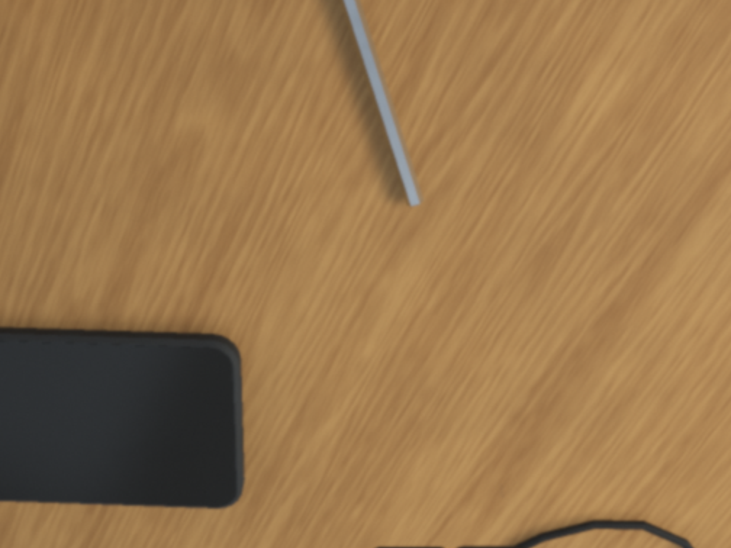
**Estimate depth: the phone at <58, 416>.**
27.6 centimeters

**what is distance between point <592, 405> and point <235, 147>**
15 centimeters

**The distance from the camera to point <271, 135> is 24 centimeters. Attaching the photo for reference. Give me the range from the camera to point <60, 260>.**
25.4 centimeters

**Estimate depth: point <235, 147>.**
24.1 centimeters

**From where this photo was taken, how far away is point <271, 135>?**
24 centimeters

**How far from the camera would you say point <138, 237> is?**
25.1 centimeters

